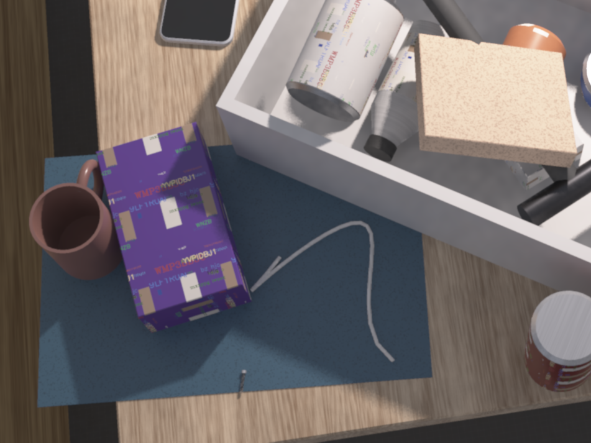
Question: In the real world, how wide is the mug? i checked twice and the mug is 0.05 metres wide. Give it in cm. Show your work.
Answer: True size = 5.0 cm (given)
So the width is 5.0 cm.
